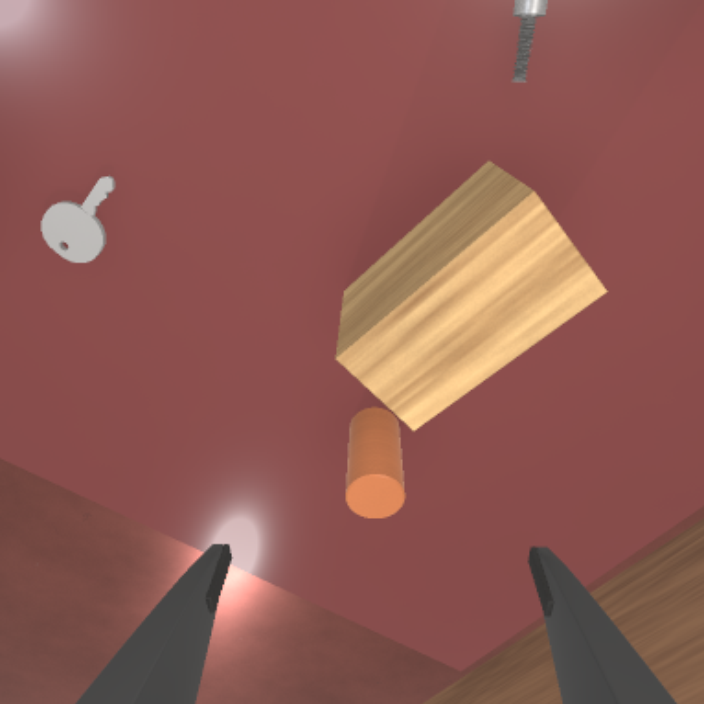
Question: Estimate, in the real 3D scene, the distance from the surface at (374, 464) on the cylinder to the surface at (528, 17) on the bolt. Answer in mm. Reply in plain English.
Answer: Looks like 186 millimeters.

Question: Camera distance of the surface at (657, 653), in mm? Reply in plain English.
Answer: The surface at (657, 653) sits about 532 millimeters away.

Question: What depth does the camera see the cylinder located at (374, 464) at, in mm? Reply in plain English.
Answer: Looks like 234 millimeters.

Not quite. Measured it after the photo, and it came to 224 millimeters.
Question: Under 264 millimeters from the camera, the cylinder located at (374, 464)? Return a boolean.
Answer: True

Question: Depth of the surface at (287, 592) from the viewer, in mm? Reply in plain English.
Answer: 336 millimeters from the camera.

